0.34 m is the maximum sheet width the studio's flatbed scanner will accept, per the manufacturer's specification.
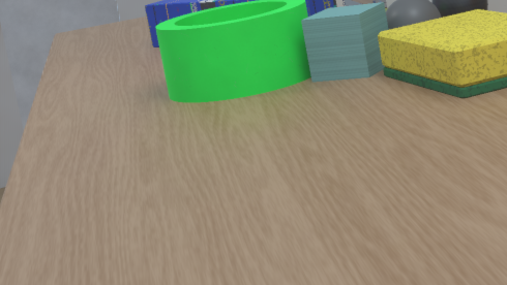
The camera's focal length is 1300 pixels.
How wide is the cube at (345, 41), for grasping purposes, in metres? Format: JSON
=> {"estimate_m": 0.05}
